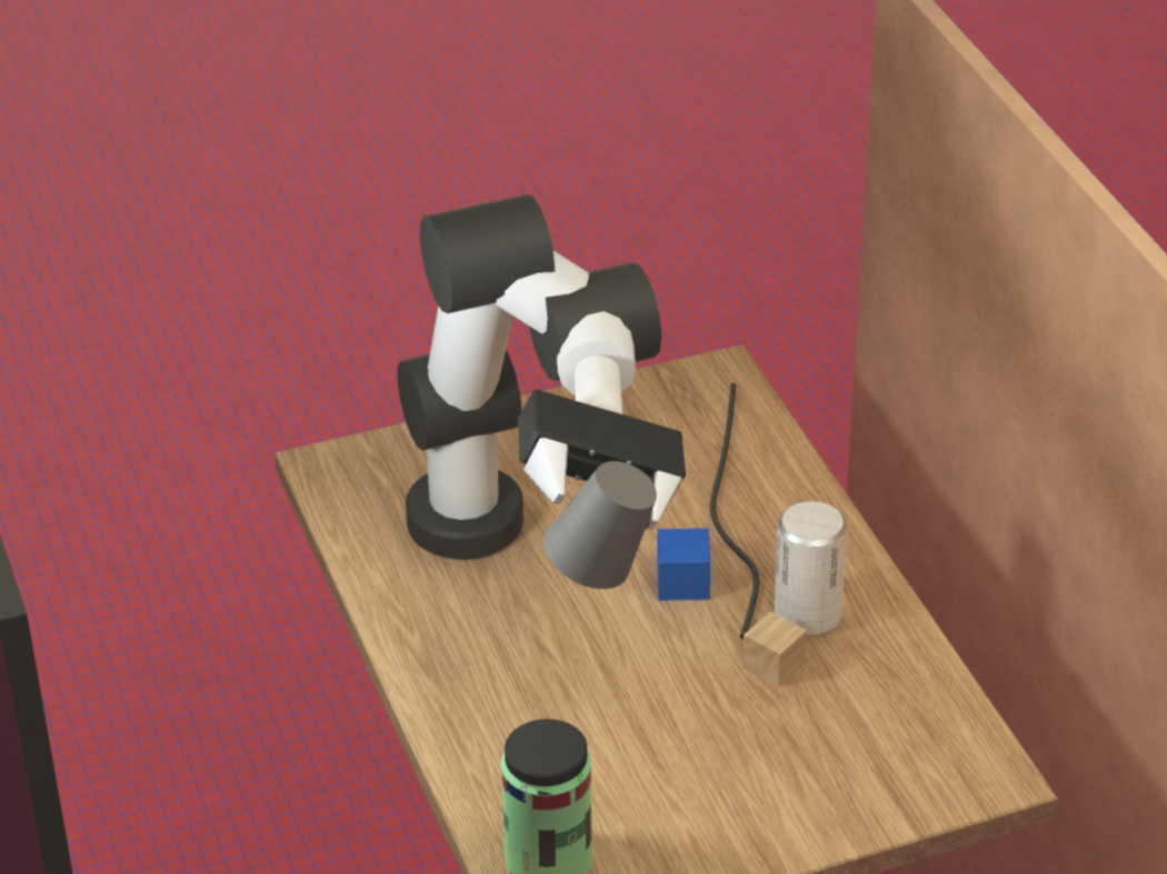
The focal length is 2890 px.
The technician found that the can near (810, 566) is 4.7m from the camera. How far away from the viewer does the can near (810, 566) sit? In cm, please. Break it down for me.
Depth = 470.0 cm (your figure)
There's nothing to calculate: the depth is 470.0 cm.
